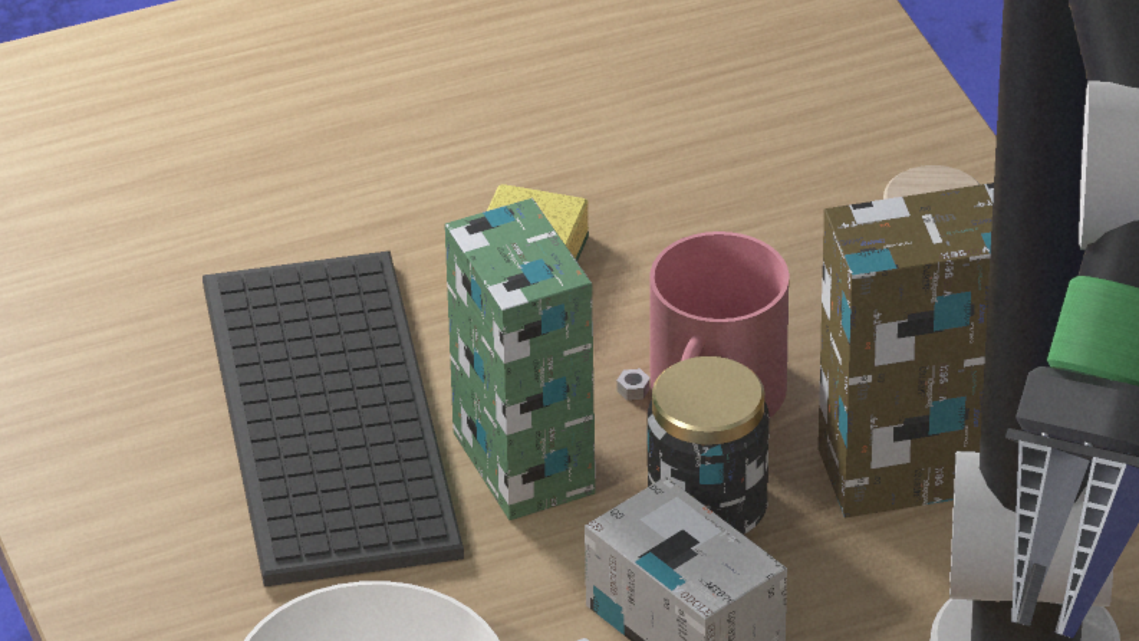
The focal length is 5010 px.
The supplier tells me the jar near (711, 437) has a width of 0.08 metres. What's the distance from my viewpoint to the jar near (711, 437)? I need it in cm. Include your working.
Actual size = 8.0 cm (given)
Opposite edges: (647, 444), (767, 446)
Size in the image = sqrt((767 - 647)^2 + (446 - 444)^2) = 120 px
Depth = focal length * actual size / size in the image = 5010 * 8.0 / 120 = 334.0 cm
